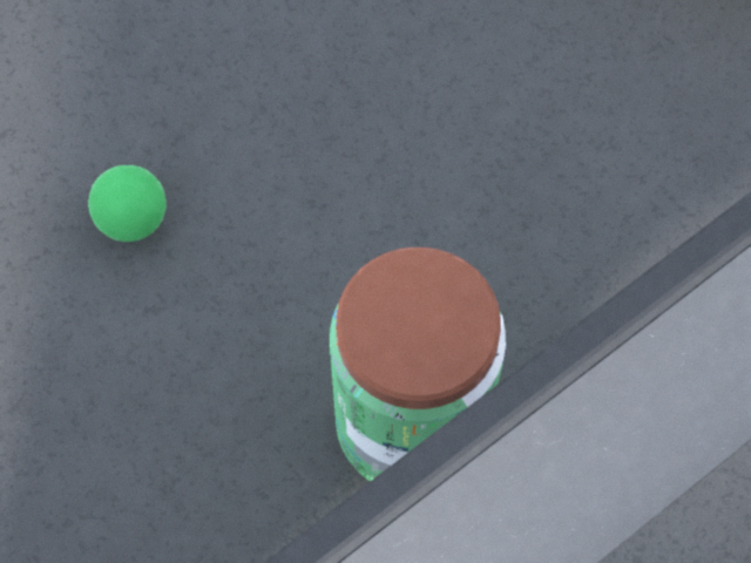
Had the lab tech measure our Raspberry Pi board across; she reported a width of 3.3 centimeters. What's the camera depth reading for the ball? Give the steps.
Physical size ≈ 3.9 cm
Endpoints: (88, 203), (166, 203)
Size in the image = 166 - 88 = 78 px
Focal length ≈ 1720 px
Depth = focal length · physical size / size in the image = 1720 · 3.9 / 78 = 86.0 cm
